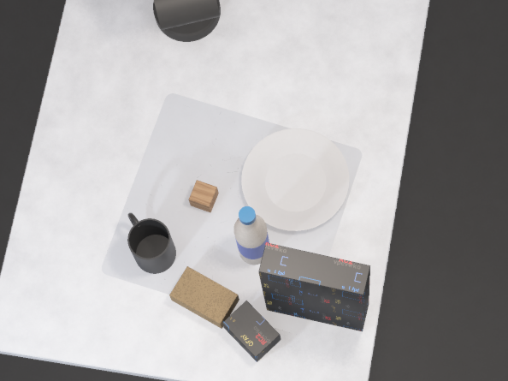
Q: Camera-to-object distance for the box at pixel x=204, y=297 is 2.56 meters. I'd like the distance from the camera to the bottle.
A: That's 2.48 meters.
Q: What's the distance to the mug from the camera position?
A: Depth: 2.62 meters.
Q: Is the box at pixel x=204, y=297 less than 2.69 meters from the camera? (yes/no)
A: yes
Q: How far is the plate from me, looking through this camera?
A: That's 2.66 meters.
